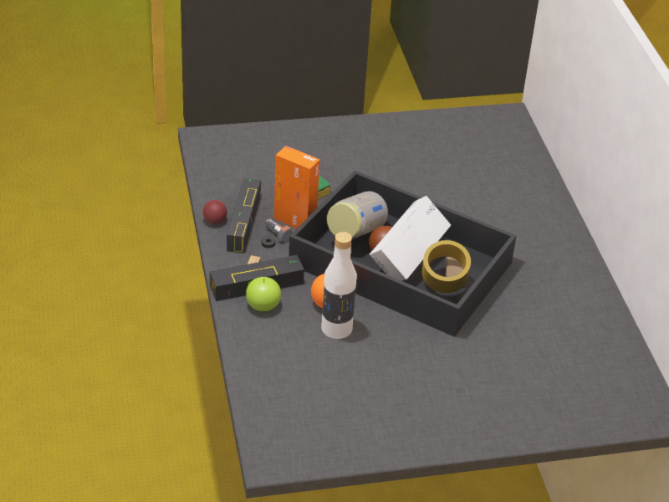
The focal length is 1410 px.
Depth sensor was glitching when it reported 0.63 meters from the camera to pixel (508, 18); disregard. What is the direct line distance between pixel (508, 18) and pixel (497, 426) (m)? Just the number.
2.23

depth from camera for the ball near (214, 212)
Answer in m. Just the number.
2.91

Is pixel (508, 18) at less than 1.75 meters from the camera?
no

